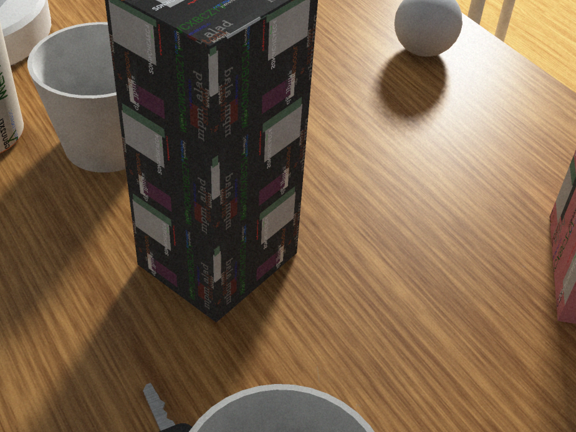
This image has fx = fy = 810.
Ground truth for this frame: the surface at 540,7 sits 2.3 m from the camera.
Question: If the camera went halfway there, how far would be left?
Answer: 1.15 m.

